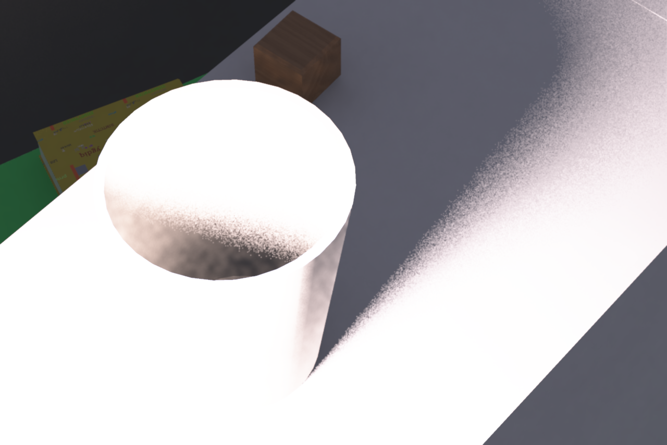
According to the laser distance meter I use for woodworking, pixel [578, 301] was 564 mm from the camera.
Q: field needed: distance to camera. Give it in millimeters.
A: 564 millimetres.
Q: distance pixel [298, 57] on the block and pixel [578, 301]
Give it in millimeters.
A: 134 millimetres.
